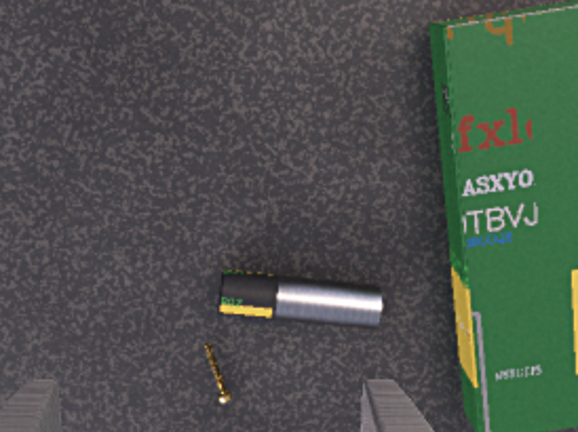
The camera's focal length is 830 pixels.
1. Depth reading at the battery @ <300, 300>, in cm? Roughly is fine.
Close to 33cm.
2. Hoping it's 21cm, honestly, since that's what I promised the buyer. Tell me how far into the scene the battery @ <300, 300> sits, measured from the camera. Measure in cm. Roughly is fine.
33cm.
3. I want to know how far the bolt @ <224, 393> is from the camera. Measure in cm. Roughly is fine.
It's roughly 36cm from the lens.
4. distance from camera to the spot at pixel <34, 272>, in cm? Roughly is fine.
I'd say 34cm.
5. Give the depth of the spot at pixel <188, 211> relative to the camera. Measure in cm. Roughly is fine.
34cm from the camera.
